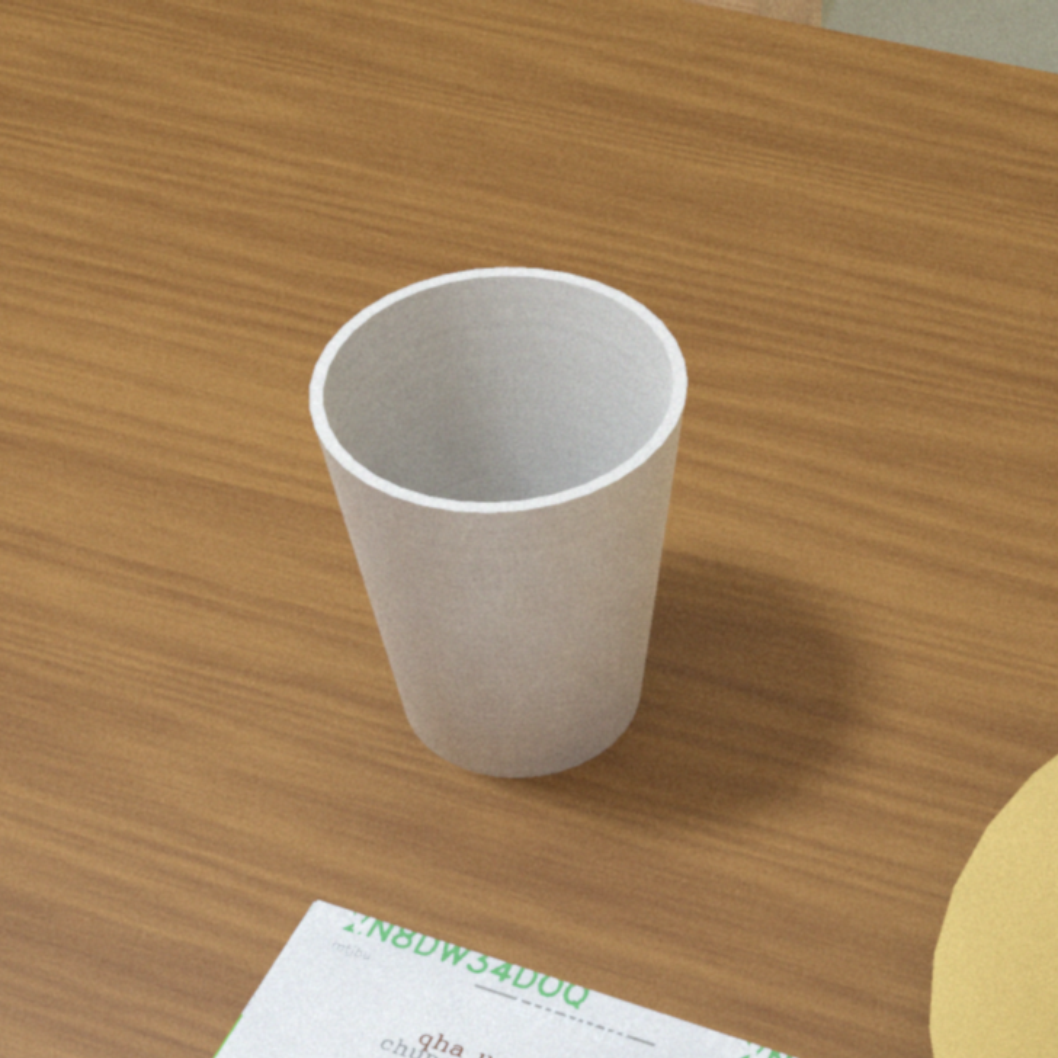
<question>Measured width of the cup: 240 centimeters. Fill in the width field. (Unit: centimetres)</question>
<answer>About 7.9 centimeters, going by the photo. Is 240 centimeters a typo?</answer>
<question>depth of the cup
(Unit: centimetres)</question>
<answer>62.5 centimeters.</answer>
